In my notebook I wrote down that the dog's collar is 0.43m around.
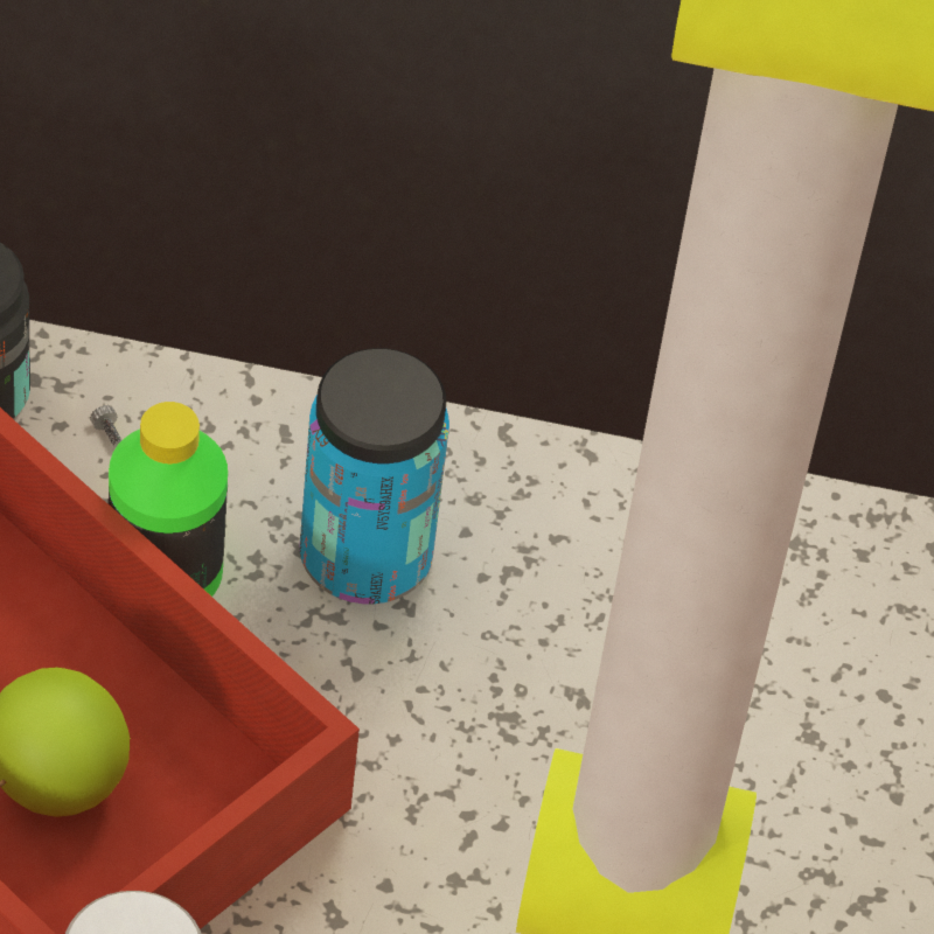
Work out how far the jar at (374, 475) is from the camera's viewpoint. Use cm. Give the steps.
Physical span ≈ 6.9 cm
Edge pixels: (306, 469), (441, 482)
Span in the image = √((441 − 306)² + (482 − 469)²) = 136 px
Focal length ≈ 3930 px
Distance from the camera = focal length × physical span ÷ span in the image = 3930 × 6.9 ÷ 136 = 199.4 cm
